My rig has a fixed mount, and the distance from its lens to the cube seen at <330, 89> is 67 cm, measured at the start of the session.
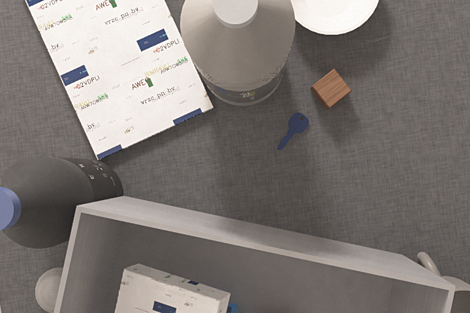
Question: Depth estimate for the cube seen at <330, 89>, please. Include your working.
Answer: Distance from the camera = 67.0 cm (your figure)
So the depth is 67.0 cm.
